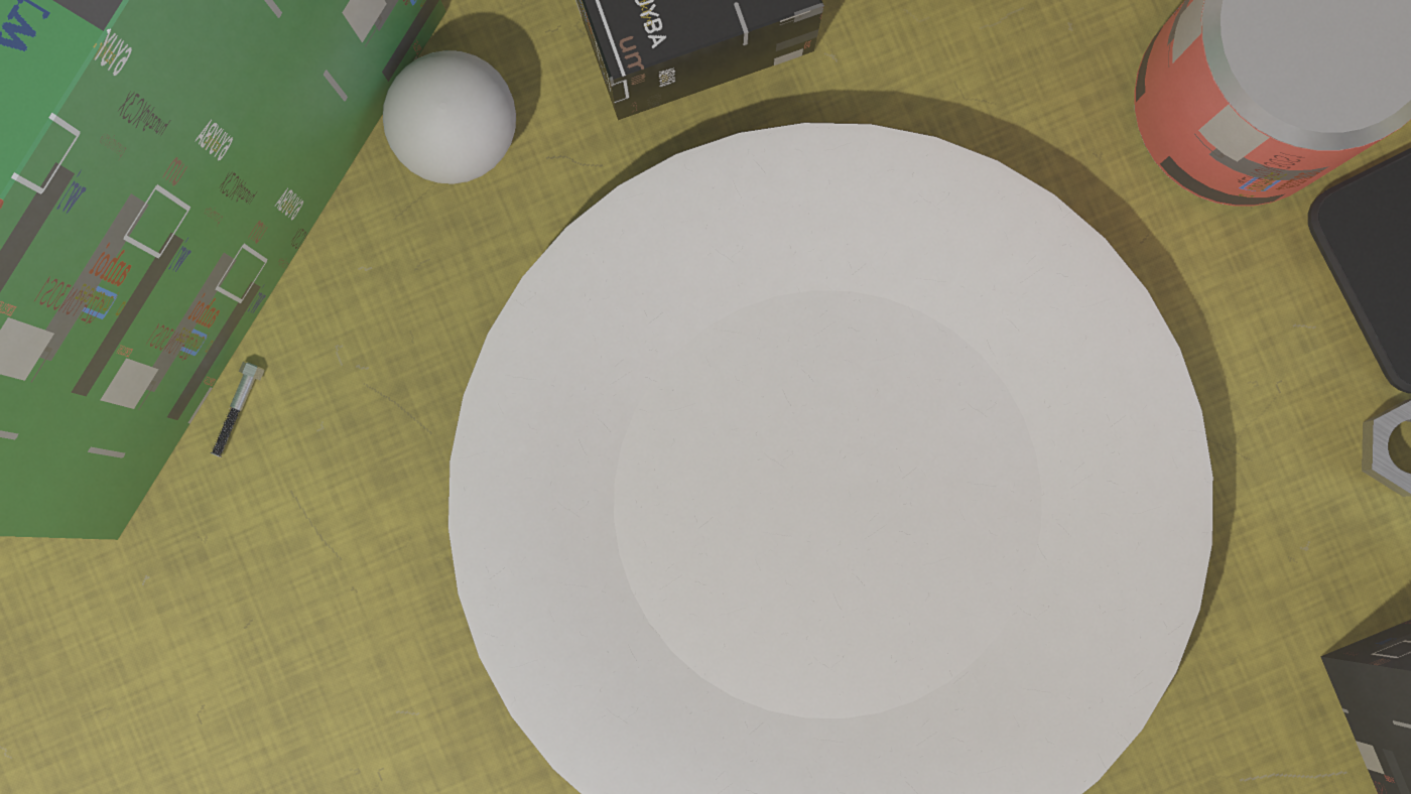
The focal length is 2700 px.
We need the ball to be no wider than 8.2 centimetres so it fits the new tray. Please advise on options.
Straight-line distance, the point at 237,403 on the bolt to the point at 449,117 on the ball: 11.2 centimetres.
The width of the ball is 3.9 centimetres.
